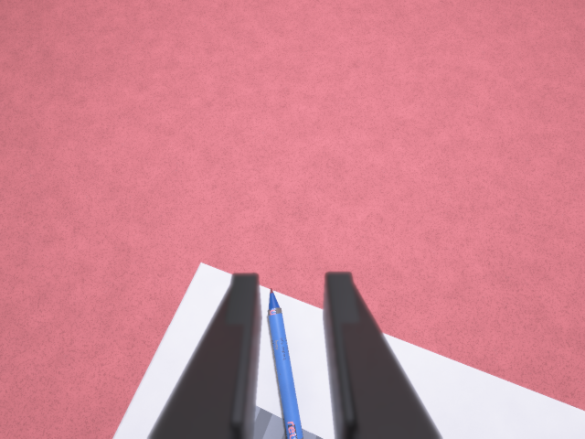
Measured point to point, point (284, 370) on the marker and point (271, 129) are 102.3 cm apart.
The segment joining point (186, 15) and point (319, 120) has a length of 69.8 cm.
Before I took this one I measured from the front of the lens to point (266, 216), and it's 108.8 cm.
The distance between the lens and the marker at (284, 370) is 27.1 cm.
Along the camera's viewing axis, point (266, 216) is 108.8 cm out.
